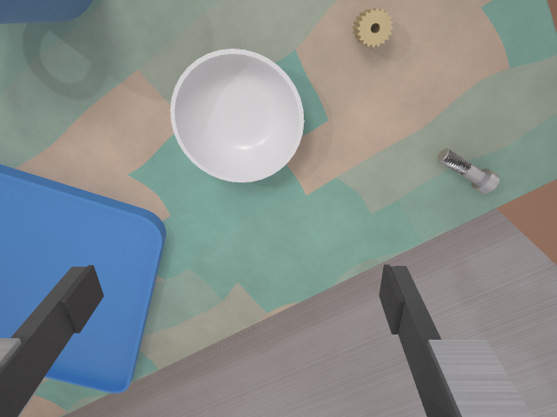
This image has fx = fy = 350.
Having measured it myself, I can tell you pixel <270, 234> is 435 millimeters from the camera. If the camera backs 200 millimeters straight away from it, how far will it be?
635 millimeters
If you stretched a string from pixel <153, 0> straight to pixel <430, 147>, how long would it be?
approx. 307 millimeters
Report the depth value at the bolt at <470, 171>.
approx. 365 millimeters
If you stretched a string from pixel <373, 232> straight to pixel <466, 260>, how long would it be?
approx. 607 millimeters
